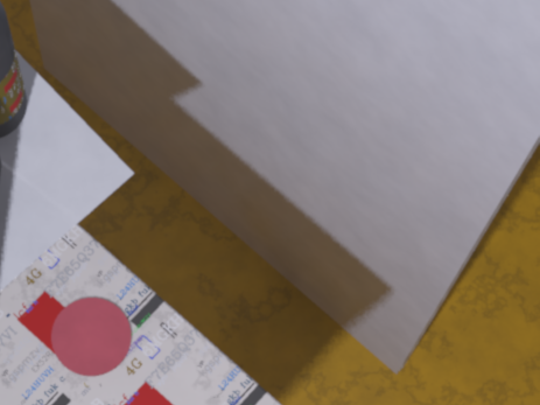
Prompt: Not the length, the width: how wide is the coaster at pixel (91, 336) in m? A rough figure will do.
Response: The coaster at pixel (91, 336): about 0.1 m.

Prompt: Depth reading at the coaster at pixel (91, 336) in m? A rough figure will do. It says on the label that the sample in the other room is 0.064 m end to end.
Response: Looks like 1.9 m.

